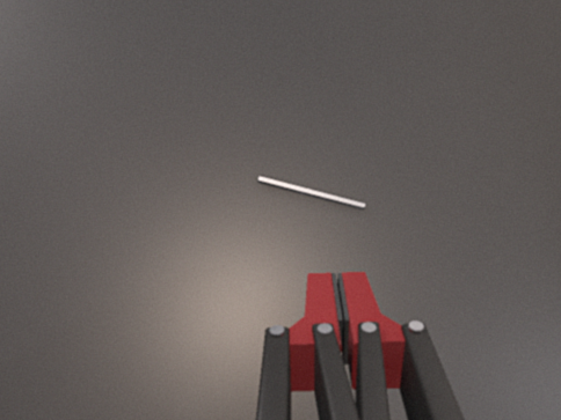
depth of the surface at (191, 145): 25 centimeters
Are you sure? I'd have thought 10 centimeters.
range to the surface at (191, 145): 25 centimeters
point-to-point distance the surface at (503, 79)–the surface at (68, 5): 24 centimeters
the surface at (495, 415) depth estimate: 23 centimeters
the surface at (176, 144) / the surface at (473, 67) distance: 18 centimeters
